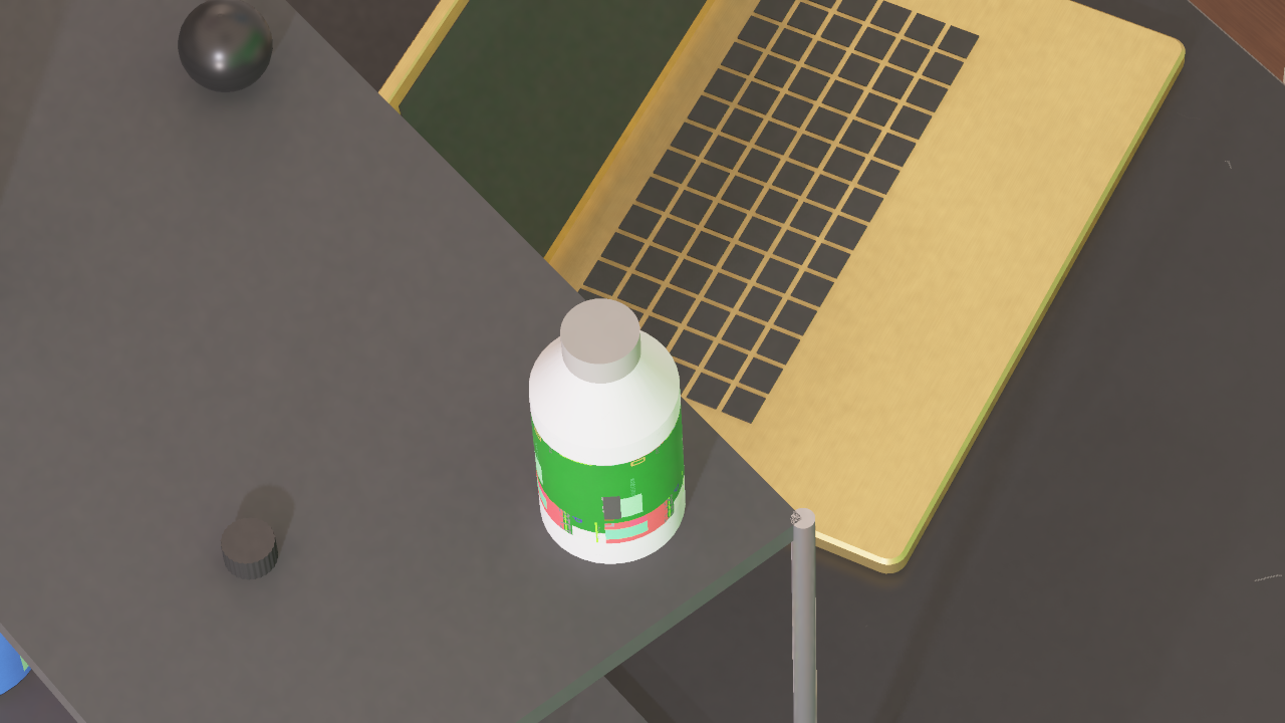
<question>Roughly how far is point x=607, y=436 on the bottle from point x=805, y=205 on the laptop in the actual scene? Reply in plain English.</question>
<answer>Just about 0.57m.</answer>
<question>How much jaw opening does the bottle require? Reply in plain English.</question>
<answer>It's about 0.06m across.</answer>
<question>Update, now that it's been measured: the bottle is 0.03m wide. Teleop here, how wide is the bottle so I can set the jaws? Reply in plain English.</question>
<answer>That's given as 0.03m.</answer>
